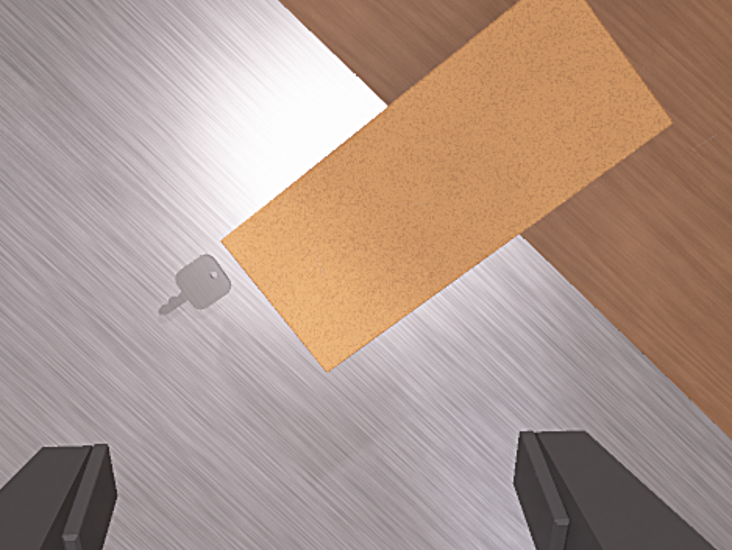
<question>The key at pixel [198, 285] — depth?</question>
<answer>Roughly 42.6 centimeters.</answer>
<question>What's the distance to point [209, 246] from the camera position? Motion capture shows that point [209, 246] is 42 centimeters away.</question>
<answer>The camera is 42 centimeters from point [209, 246].</answer>
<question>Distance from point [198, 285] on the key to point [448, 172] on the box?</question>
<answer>15 centimeters</answer>
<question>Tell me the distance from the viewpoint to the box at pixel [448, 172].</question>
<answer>That's 36.3 centimeters.</answer>
